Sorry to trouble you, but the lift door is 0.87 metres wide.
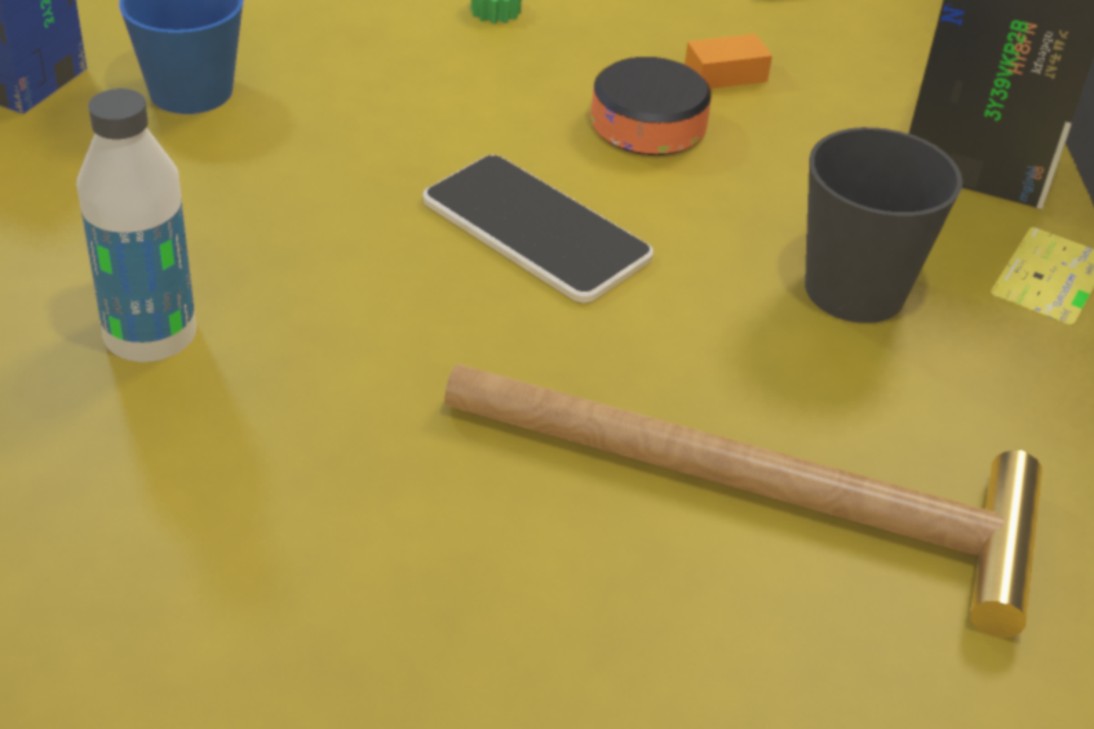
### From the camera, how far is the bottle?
0.827 metres.

